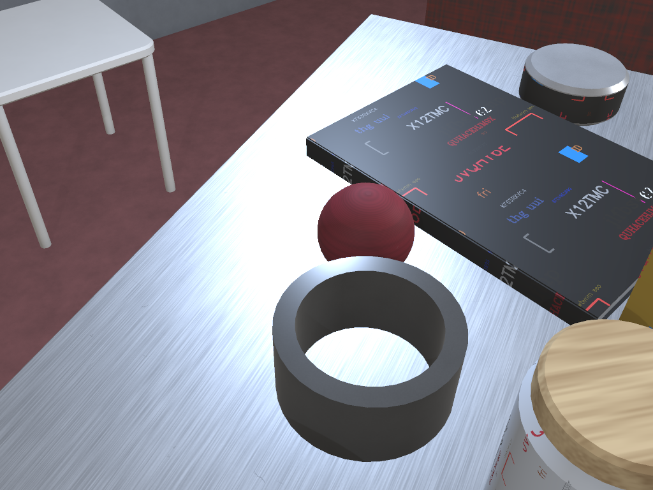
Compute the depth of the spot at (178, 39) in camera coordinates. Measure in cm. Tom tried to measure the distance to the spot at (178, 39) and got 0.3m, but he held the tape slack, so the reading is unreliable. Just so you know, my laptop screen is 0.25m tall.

268.9

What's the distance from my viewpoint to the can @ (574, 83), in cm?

55

